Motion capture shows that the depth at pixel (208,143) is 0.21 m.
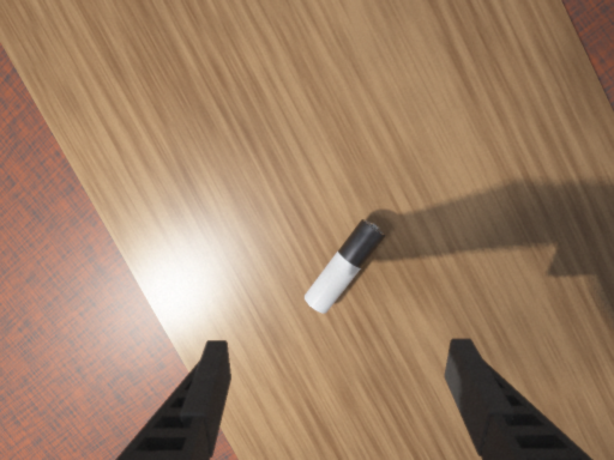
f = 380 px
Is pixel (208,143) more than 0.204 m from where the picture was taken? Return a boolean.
True

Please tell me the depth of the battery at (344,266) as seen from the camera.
Roughly 0.194 m

